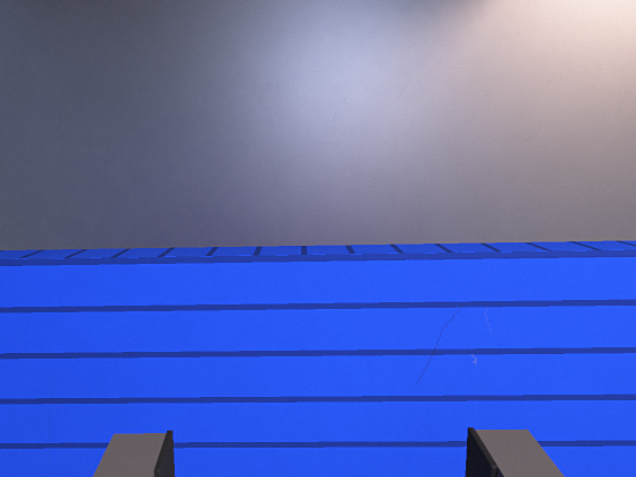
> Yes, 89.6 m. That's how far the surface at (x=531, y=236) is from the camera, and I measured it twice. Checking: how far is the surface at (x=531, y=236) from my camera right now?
I think there's been a mix-up: it looks like 89.6 cm, not 89.6 m.
